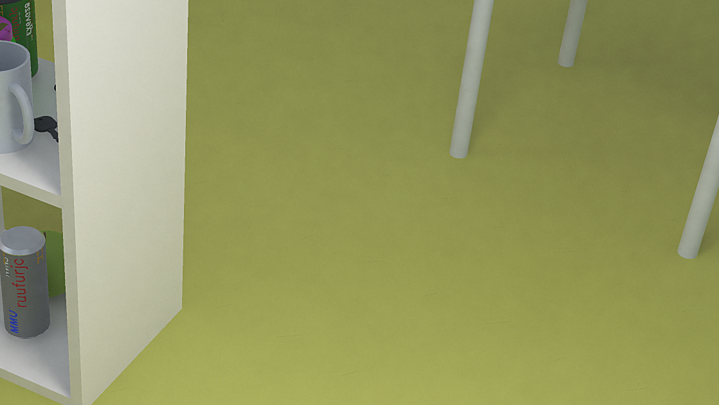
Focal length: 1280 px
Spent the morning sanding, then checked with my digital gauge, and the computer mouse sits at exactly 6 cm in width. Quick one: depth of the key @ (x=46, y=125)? About 139 cm
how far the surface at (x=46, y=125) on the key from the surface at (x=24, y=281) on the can About 20 cm
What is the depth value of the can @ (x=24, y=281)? About 147 cm
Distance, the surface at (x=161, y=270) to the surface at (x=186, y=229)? About 23 cm
